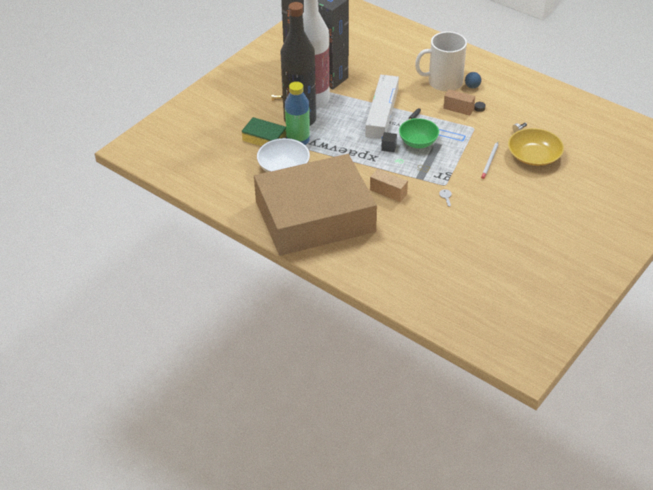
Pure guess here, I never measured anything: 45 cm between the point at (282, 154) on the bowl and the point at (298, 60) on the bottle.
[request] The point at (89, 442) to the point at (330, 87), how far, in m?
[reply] 1.2
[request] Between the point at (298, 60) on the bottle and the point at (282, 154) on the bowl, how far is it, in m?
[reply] 0.21
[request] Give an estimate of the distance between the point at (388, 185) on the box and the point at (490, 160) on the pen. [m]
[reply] 0.25
